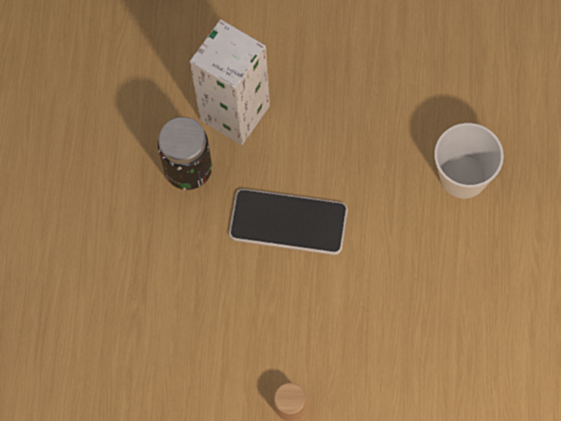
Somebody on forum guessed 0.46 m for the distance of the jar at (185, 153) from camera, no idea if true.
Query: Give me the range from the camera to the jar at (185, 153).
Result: 2.08 m
